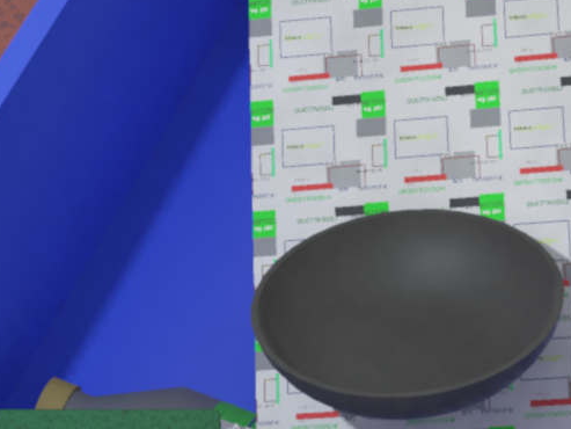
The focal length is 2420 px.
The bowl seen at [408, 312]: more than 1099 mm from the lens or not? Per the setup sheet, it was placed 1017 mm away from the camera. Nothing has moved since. No.
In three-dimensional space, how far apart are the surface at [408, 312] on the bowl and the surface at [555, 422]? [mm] 76 mm.
